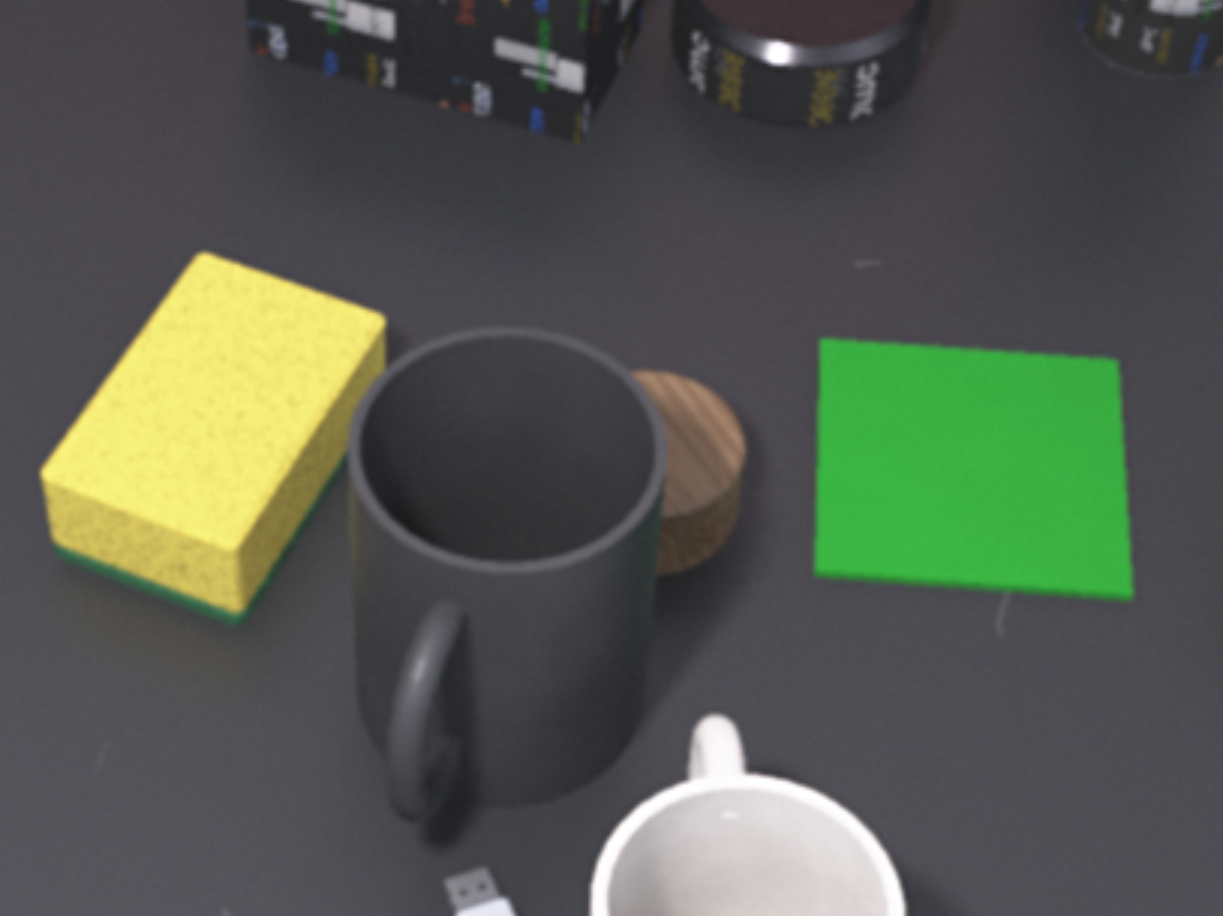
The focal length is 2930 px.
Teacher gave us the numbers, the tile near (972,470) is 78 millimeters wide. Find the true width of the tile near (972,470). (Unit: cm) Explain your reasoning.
True size ≈ 7.8 cm (your figure)
No estimate is needed, so the answer is 7.8 cm.
